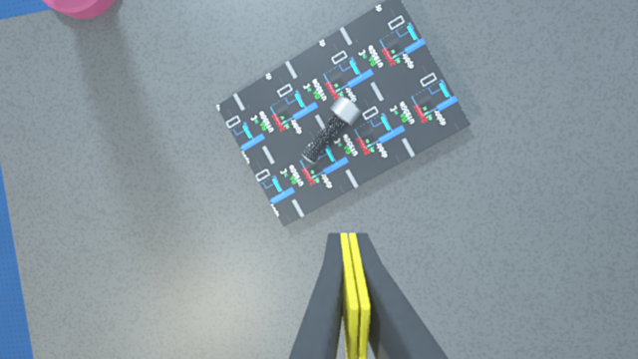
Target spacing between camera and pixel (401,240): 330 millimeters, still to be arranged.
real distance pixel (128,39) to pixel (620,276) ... 529 millimeters
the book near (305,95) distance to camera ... 358 millimeters
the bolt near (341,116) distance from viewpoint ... 330 millimeters
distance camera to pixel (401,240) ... 369 millimeters
